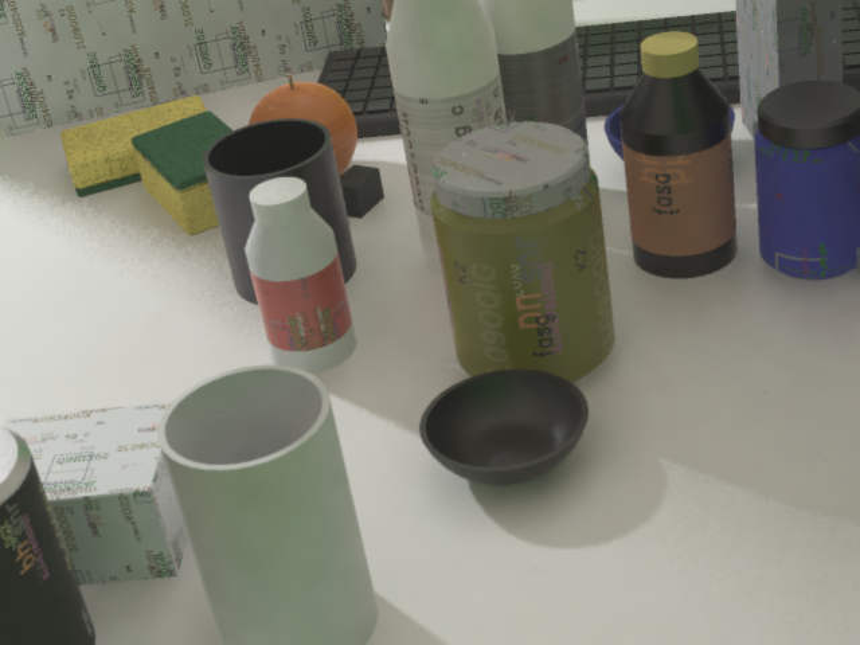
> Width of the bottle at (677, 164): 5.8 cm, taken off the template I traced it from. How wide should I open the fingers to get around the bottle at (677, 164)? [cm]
5.8 cm.
